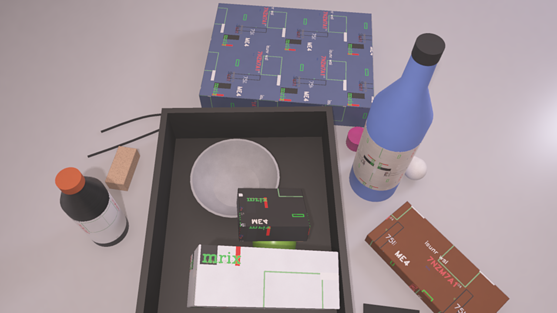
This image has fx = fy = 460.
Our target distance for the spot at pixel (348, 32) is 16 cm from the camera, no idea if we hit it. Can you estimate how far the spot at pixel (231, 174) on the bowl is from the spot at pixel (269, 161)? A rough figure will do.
6 cm.
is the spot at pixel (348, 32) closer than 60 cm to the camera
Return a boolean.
False
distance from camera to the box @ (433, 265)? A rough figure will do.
63 cm.
